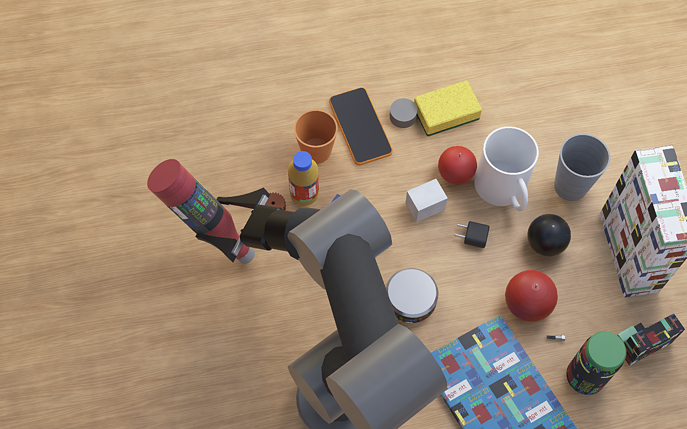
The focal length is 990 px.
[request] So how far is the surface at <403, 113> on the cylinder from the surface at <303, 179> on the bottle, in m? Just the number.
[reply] 0.25
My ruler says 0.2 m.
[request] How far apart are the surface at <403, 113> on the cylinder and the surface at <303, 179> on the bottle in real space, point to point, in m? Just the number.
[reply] 0.2
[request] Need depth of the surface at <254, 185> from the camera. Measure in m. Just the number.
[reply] 1.38
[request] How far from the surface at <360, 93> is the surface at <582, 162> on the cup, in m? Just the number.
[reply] 0.33
